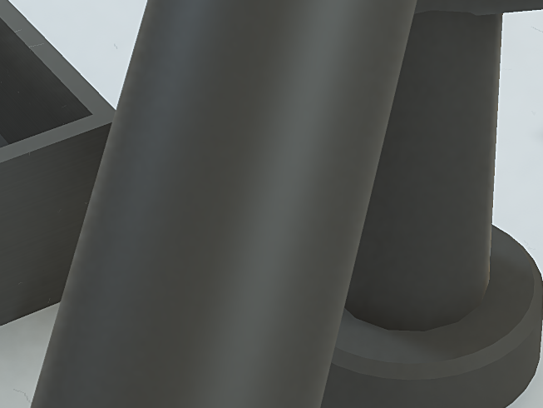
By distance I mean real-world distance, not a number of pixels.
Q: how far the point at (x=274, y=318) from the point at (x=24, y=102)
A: 42 cm
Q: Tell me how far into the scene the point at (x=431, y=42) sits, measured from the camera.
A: 57 cm
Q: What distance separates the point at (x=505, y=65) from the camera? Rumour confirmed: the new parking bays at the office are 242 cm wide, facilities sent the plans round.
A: 84 cm
